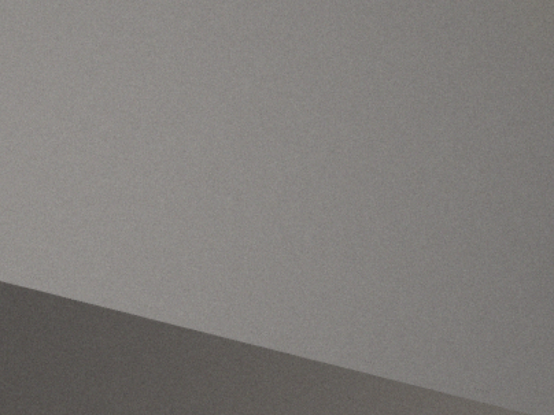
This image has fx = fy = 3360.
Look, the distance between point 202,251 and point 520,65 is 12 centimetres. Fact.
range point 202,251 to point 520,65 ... 12 centimetres
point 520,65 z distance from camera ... 104 centimetres
